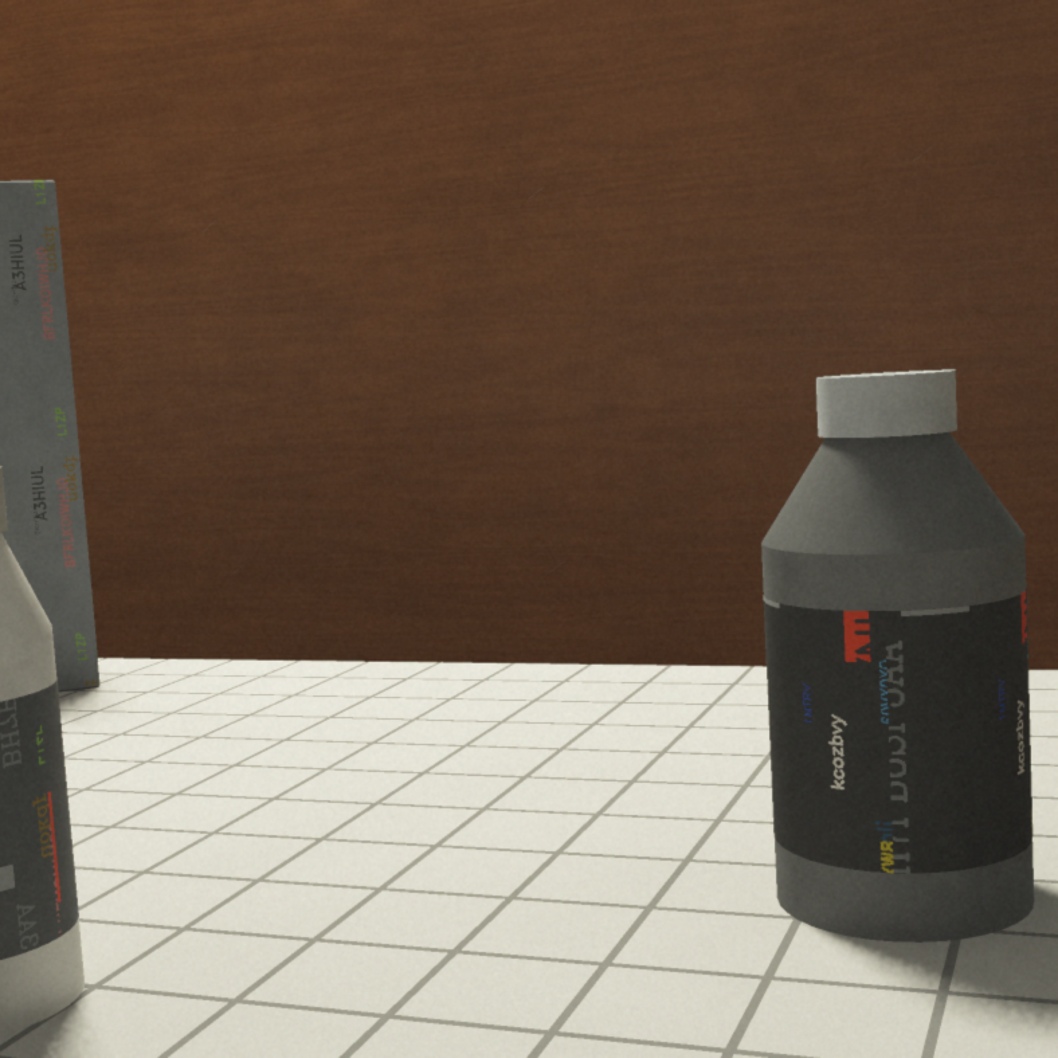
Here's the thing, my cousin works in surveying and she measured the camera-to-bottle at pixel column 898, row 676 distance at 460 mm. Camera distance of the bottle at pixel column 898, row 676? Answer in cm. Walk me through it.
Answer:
Distance ≈ 46.0 cm (from the question)
Answer: 46.0 cm
